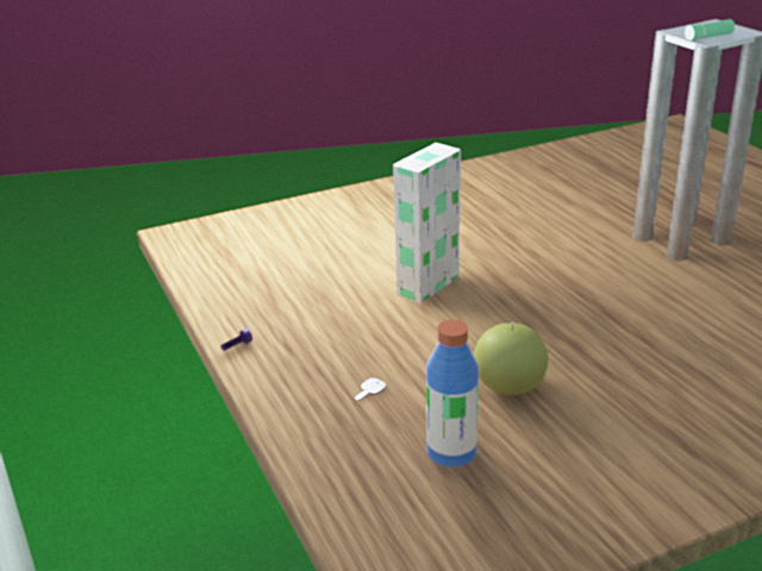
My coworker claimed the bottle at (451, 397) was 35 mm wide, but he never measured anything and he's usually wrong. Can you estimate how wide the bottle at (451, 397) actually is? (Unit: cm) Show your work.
Distance: about 95.3 cm
Opposite edges: (426, 393), (478, 393)
Size in pixels = 478 - 426 = 52 px
Focal length: about 950 px
Physical size = distance * size in pixels / focal length = 95.3 * 52 / 950 = 5.2 cm
